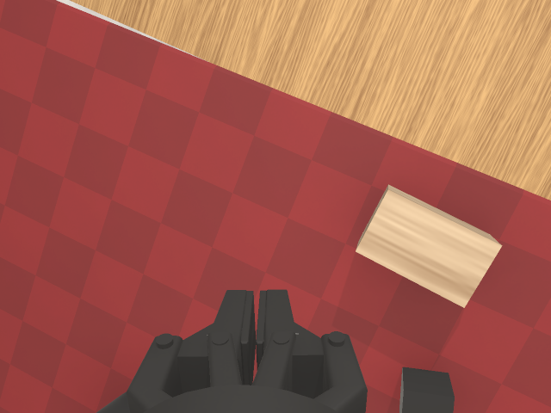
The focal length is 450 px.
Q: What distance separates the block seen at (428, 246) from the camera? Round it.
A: 17 cm
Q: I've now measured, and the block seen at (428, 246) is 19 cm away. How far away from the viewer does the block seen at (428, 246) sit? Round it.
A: 19 cm
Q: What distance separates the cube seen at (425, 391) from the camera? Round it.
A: 20 cm
